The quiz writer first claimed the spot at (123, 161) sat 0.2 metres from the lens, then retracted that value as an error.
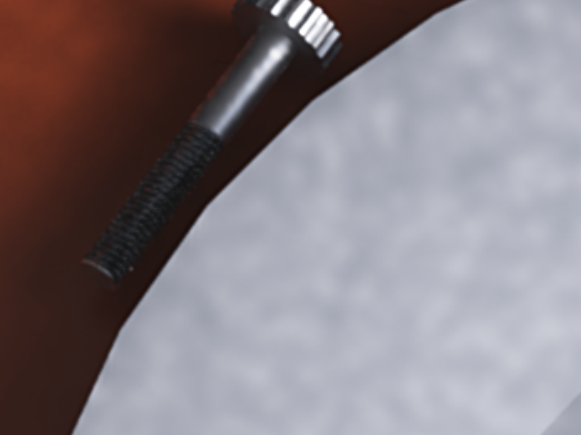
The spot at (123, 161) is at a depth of 0.59 metres.
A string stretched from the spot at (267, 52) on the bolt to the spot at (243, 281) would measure 0.03 metres.
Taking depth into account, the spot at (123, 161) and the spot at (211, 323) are 0.04 metres apart.
